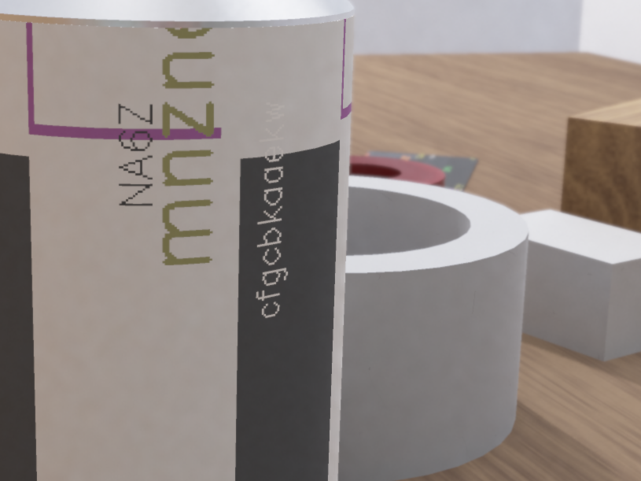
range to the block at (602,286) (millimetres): 391
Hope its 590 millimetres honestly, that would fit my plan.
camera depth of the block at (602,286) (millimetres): 391
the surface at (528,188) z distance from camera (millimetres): 623
